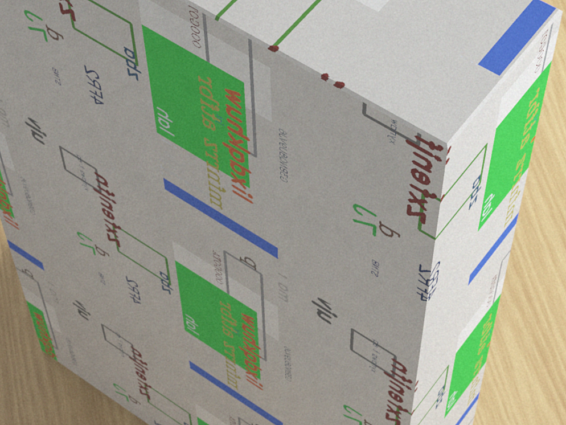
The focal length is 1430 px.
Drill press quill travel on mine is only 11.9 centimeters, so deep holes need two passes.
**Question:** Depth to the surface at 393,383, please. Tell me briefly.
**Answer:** 44.8 centimeters, roughly.

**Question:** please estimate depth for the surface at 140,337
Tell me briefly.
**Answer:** 56.2 centimeters from the camera.

